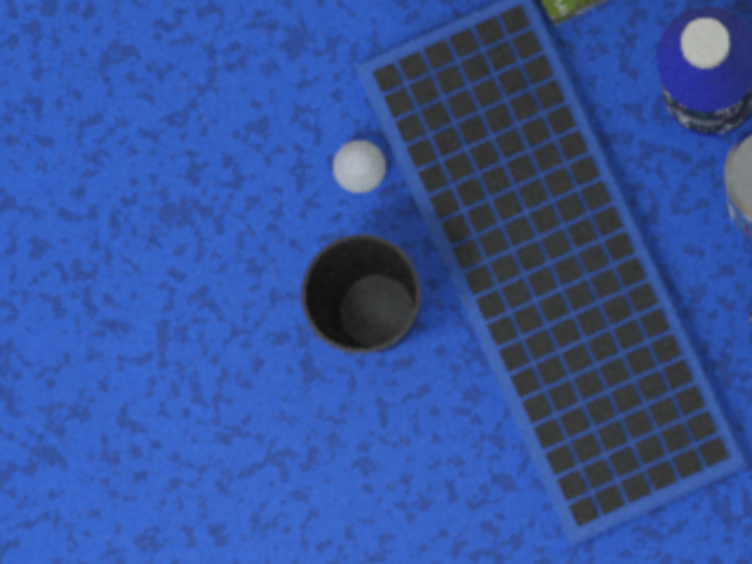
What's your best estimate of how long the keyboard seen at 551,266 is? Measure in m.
0.36 meters
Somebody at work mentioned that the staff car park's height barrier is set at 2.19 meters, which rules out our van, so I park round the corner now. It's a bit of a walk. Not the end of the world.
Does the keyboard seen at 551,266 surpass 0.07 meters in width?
Yes
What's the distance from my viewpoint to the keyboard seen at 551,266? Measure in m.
2.73 meters
